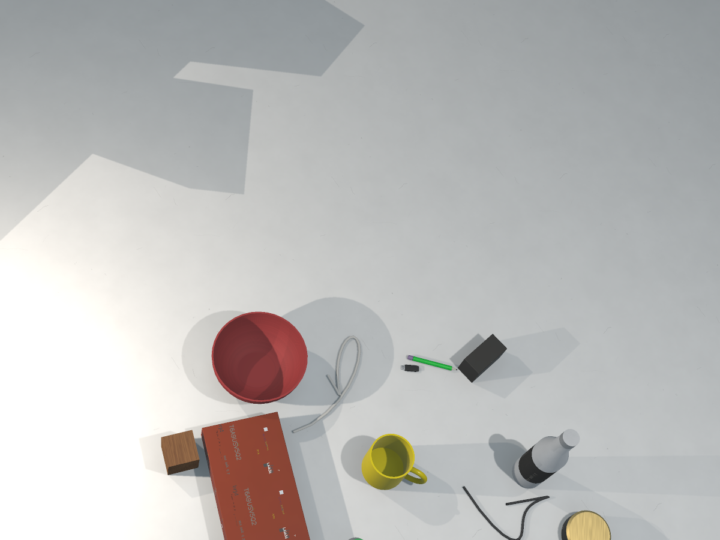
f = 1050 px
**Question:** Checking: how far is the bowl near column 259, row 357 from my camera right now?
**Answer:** Approximately 1.95 meters.

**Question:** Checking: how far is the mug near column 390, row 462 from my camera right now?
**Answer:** Approximately 1.91 meters.

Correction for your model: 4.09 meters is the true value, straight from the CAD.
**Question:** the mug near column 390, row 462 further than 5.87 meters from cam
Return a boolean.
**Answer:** False

